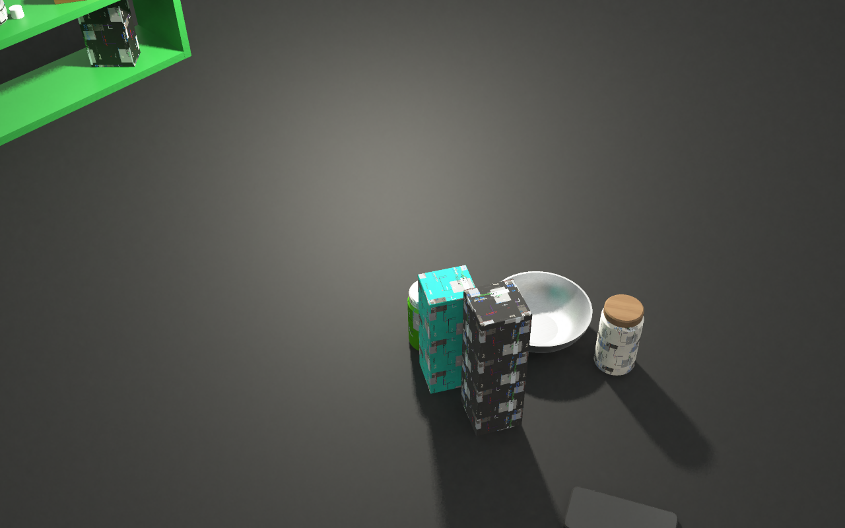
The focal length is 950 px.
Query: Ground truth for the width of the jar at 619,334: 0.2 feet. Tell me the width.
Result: 0.2 feet
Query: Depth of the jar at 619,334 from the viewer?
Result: 4.5 feet
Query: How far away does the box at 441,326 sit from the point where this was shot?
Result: 4.4 feet
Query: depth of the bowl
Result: 5.1 feet
